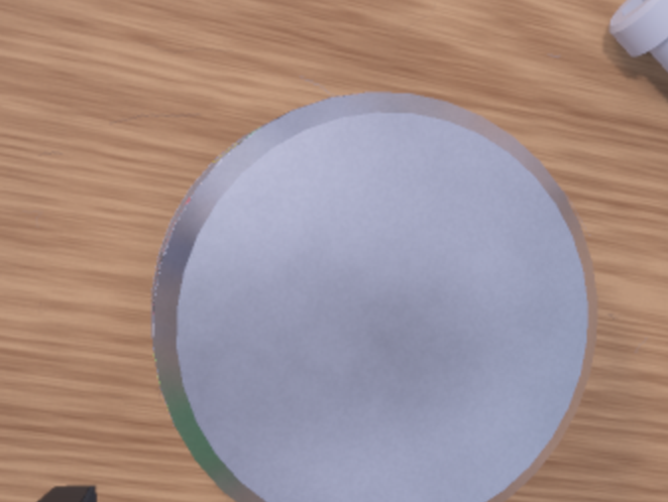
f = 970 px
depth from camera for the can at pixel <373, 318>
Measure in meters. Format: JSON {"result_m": 0.176}
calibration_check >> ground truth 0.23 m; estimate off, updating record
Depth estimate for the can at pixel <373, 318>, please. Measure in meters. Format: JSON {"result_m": 0.23}
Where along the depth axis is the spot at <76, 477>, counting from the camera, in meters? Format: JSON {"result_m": 0.265}
